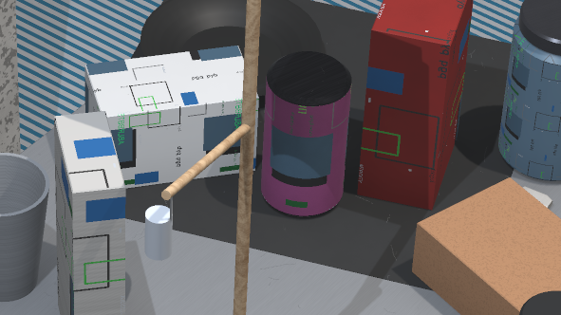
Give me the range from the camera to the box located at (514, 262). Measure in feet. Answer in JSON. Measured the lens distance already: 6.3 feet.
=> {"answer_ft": 6.3}
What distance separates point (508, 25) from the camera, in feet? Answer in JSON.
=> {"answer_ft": 11.1}
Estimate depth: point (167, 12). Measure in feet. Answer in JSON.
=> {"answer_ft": 7.2}
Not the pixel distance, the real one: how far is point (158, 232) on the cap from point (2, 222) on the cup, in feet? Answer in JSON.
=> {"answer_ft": 1}
